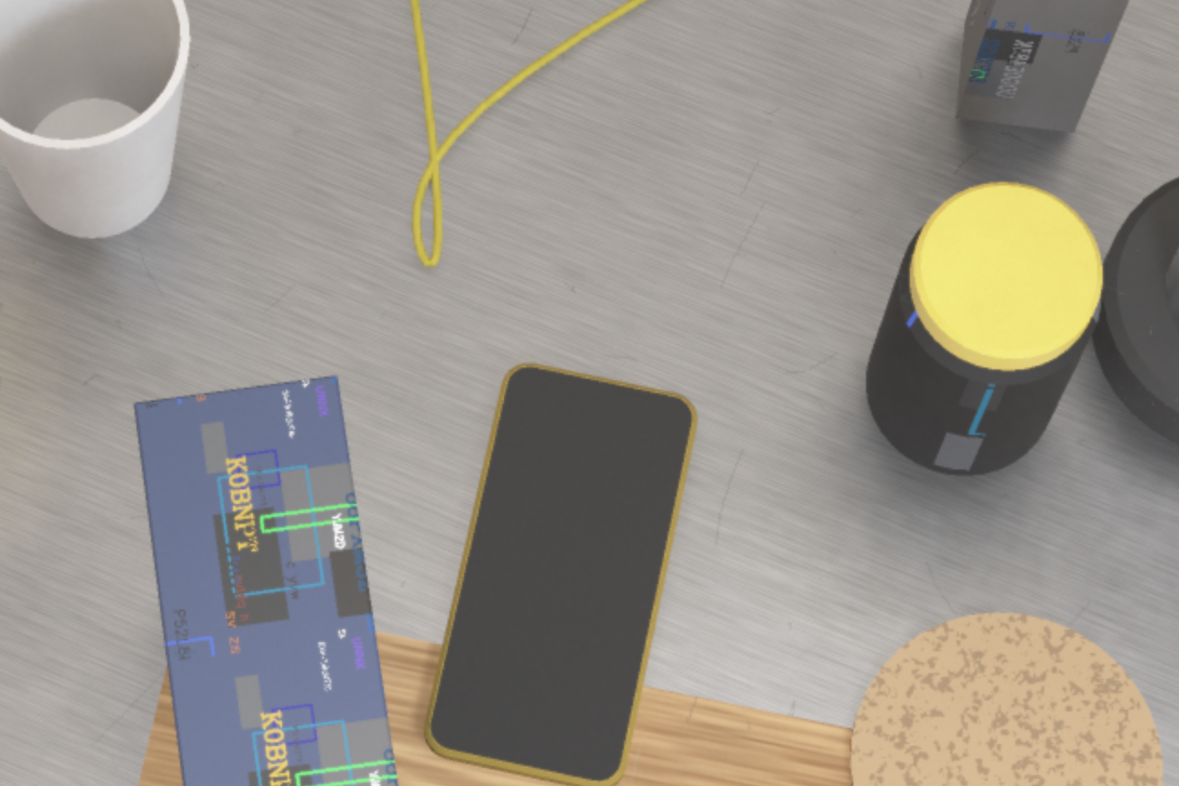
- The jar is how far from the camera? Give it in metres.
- 1.26m
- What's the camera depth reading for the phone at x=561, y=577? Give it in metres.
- 1.35m
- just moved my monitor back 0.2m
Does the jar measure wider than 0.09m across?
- no
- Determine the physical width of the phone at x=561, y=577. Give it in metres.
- 0.07m
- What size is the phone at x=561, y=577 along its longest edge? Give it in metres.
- 0.14m
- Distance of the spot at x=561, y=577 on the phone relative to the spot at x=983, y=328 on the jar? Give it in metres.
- 0.18m
